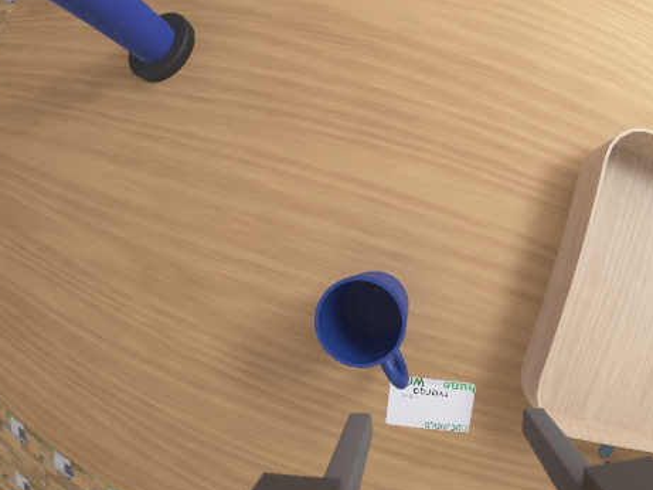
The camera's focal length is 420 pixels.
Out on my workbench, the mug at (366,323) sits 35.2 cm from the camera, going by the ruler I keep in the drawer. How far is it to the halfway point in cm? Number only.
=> 17.6
